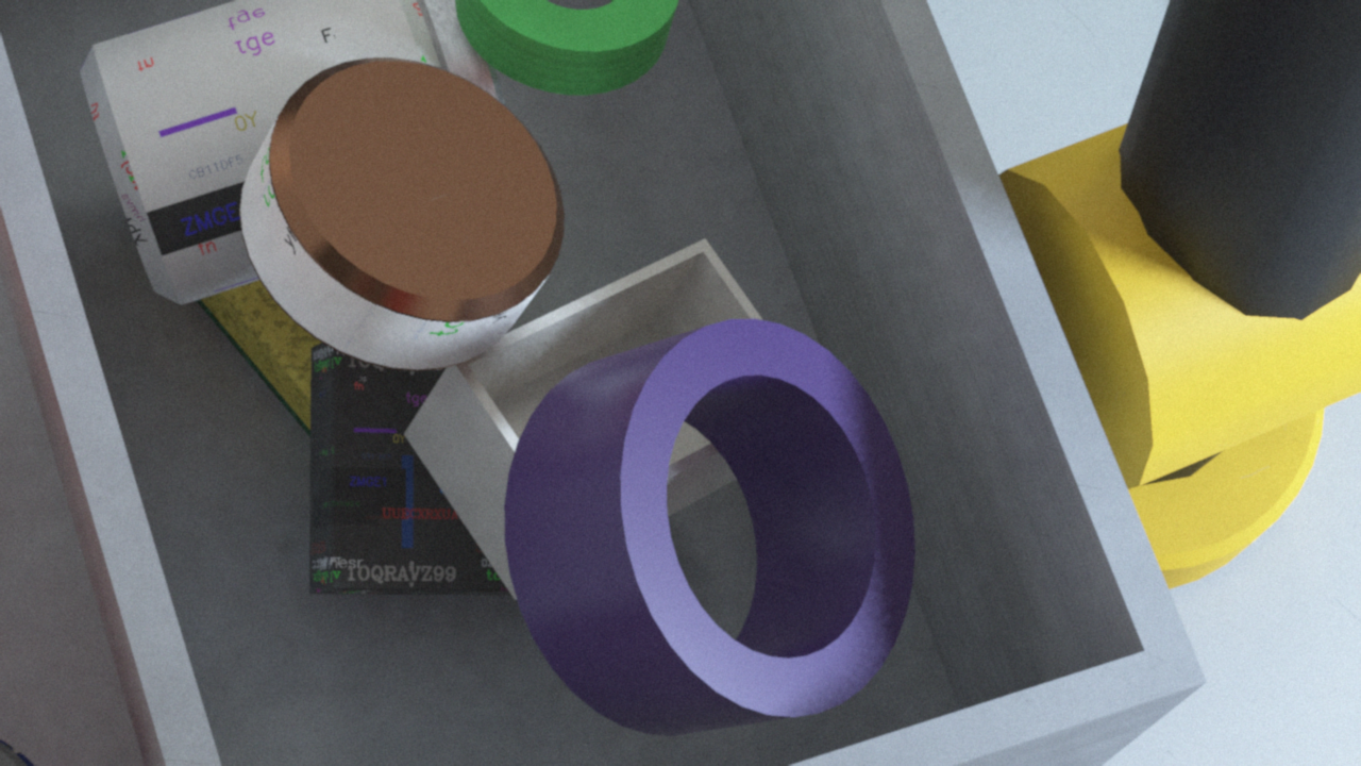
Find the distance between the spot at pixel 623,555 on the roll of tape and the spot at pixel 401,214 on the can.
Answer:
Roughly 115 mm in a straight line.
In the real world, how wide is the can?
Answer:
83 mm wide.
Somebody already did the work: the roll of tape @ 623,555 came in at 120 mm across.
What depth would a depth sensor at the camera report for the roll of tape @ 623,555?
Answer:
The camera is 743 mm from the roll of tape @ 623,555.
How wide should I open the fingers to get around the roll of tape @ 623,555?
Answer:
That's given as 120 mm.
